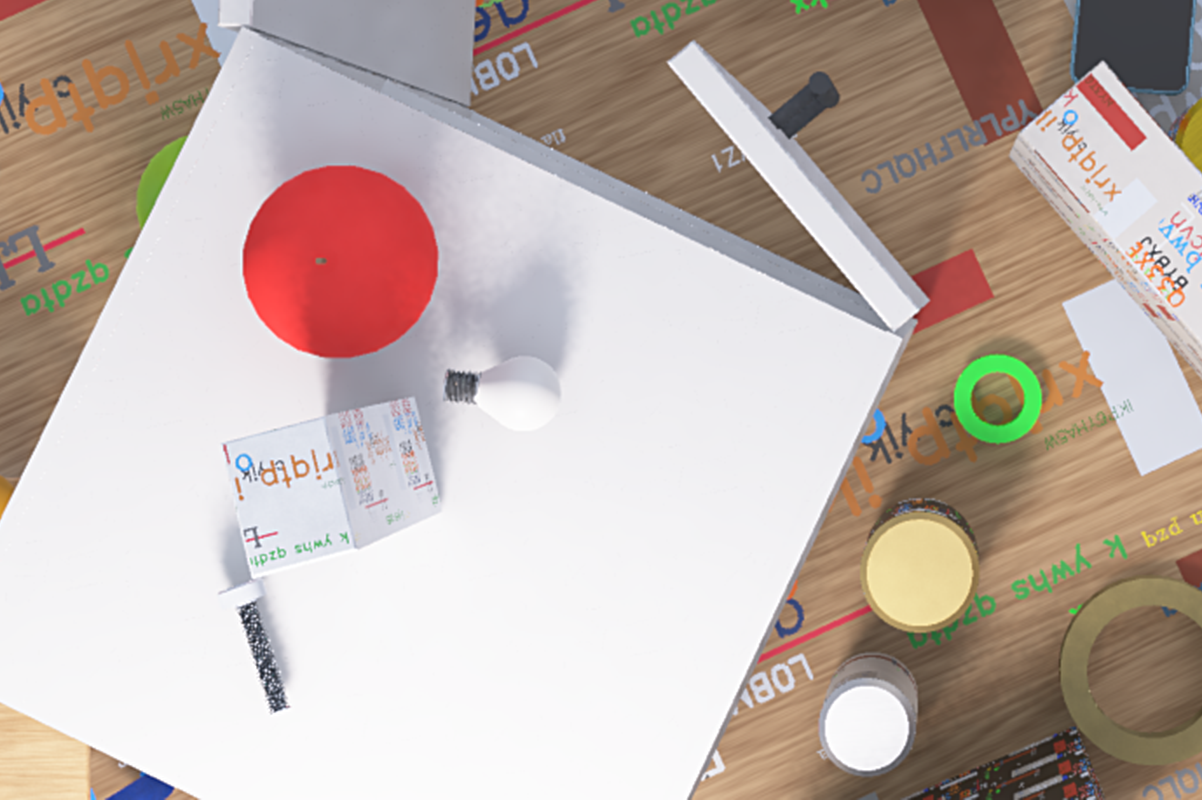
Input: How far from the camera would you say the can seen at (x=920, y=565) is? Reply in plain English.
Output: That's 181.1 cm.
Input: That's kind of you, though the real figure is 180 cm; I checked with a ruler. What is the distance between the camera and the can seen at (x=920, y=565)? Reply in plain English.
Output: 180 cm.
